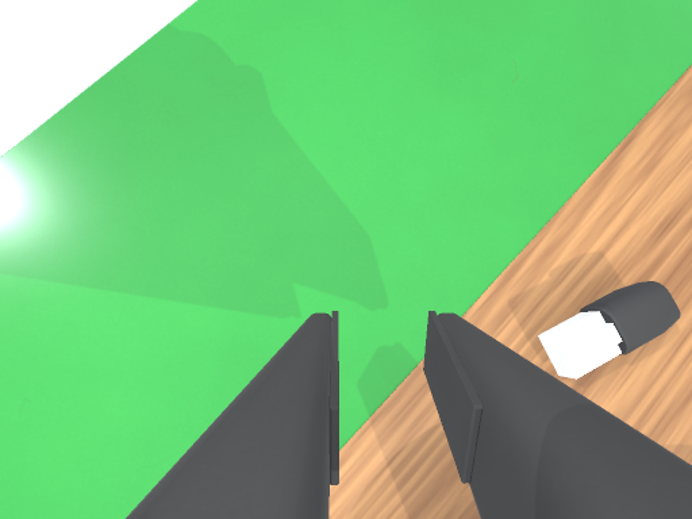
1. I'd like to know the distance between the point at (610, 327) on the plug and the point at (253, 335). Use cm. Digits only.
9
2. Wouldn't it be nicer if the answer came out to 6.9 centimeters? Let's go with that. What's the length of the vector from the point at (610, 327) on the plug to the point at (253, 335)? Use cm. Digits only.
9
